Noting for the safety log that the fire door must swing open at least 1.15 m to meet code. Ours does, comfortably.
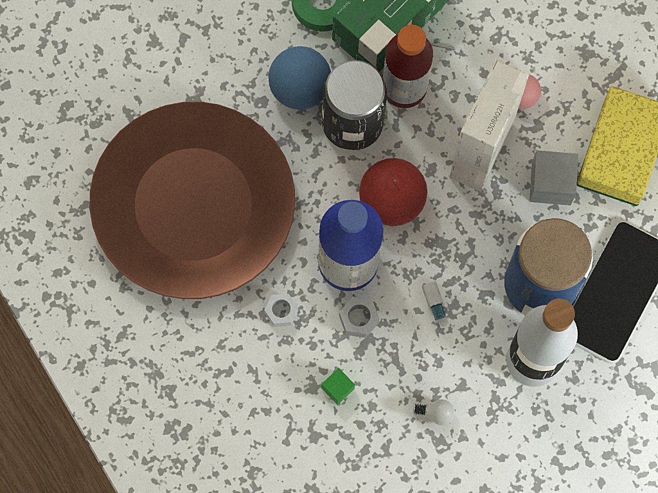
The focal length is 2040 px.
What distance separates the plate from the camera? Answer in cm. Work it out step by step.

Real span: about 22.5 cm
Edge pixels: (89, 200), (294, 200)
Span in the image = 294 - 89 = 205 px
Depth = focal length * real span / span in the image = 2040 * 22.5 / 205 = 223.9 cm
